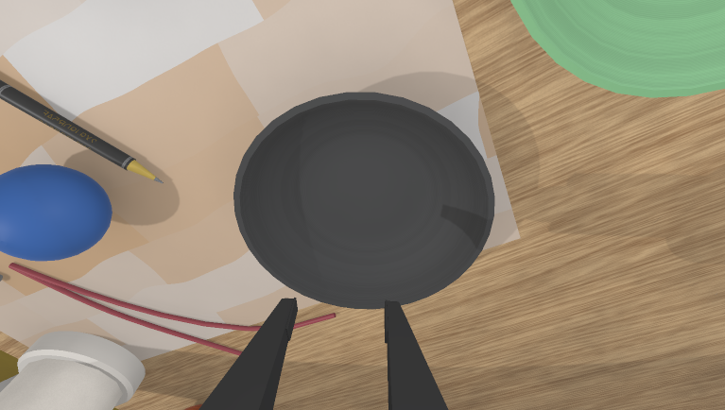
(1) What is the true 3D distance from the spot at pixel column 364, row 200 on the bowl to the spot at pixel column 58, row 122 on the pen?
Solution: Estimated: 160 mm.
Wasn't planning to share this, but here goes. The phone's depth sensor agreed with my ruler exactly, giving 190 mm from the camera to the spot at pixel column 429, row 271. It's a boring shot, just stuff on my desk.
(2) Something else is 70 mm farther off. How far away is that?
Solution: That comes to 260 mm.
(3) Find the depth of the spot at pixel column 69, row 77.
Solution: The camera is 162 mm from the spot at pixel column 69, row 77.
